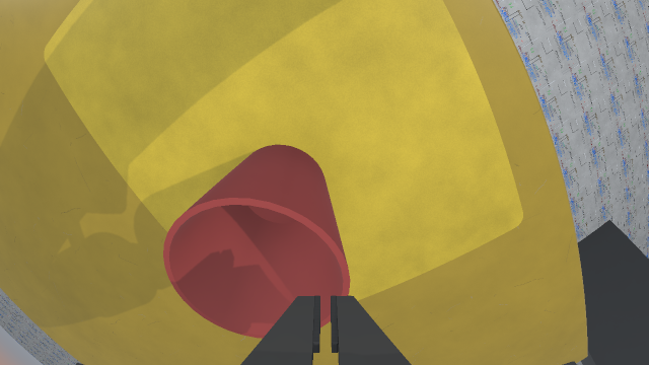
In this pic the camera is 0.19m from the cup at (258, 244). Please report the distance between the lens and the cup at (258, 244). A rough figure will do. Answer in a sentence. The distance between the lens and the cup at (258, 244) is 0.19m.
